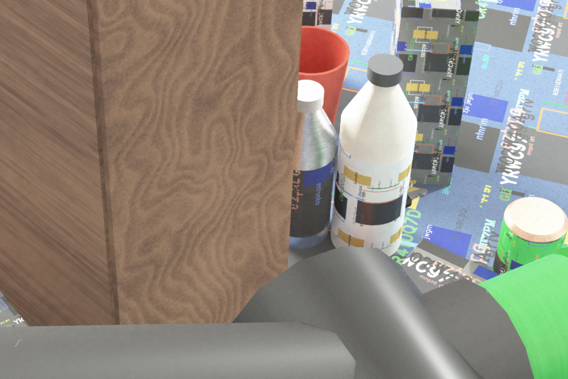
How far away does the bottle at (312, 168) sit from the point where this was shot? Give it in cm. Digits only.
114.7

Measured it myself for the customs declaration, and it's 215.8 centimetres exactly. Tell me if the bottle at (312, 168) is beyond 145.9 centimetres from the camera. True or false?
true

